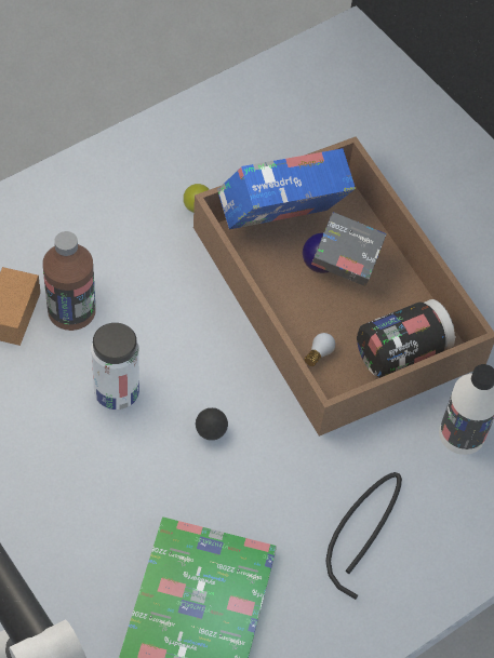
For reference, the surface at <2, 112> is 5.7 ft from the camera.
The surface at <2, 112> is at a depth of 5.7 ft.
